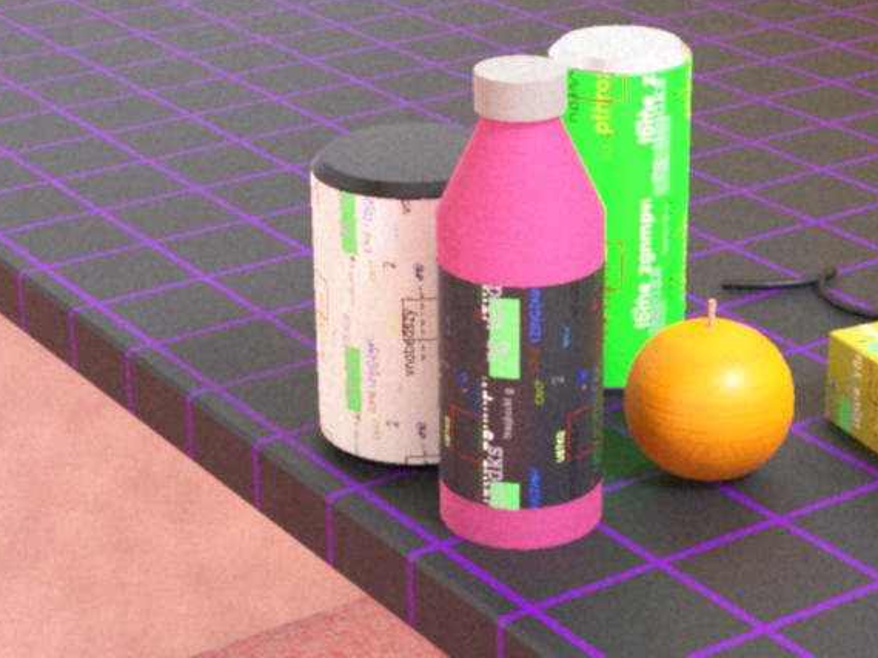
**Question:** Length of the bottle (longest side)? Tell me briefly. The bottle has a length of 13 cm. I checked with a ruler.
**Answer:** 13 cm, as you mentioned.

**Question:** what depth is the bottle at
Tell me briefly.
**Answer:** 58.3 cm from the camera.

